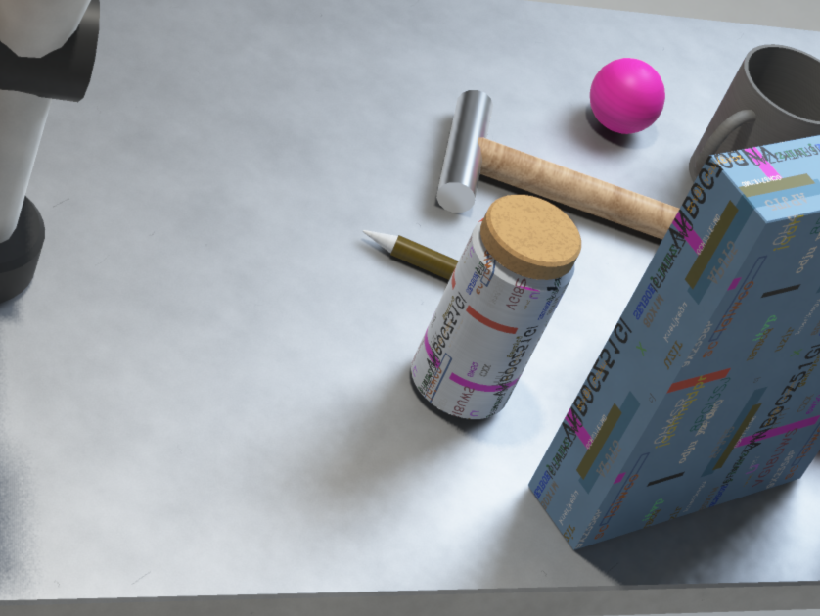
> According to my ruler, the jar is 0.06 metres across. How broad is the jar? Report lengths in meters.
0.06
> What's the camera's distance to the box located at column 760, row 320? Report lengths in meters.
1.15
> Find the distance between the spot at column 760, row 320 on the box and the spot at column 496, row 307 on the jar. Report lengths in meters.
0.16
